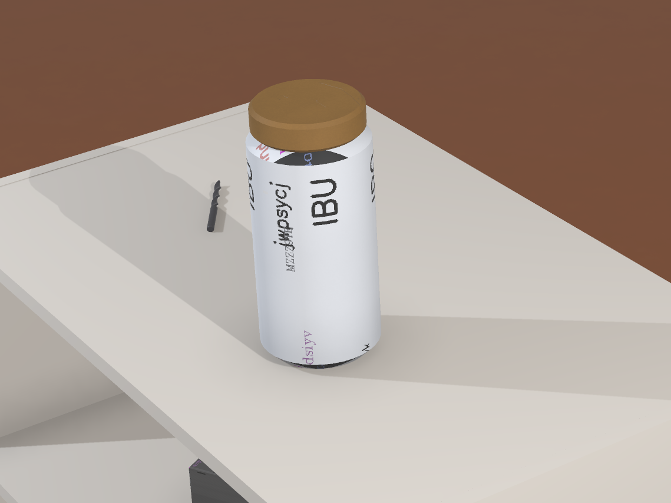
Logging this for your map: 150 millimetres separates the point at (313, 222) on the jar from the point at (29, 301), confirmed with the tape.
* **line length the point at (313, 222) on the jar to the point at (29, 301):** 150 millimetres
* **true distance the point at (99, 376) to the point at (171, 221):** 131 millimetres
